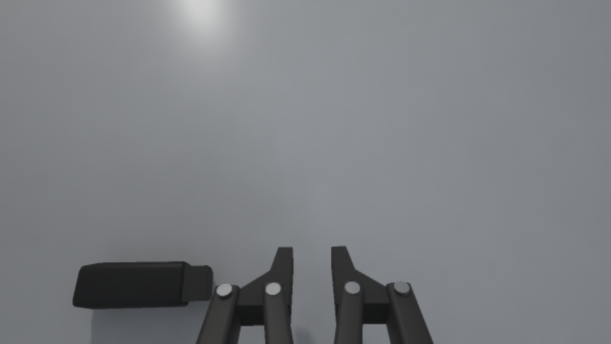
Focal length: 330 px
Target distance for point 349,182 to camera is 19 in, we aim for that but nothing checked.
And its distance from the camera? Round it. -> 6 in
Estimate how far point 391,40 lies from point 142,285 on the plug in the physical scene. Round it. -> 7 in
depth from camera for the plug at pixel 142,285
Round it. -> 5 in
